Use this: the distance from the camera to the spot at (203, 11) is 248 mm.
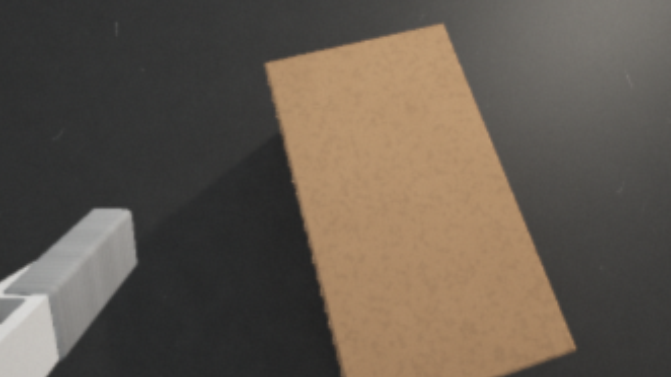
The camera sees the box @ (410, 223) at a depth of 158 mm.
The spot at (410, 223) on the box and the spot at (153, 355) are 116 mm apart.
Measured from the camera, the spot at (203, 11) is 248 mm away.
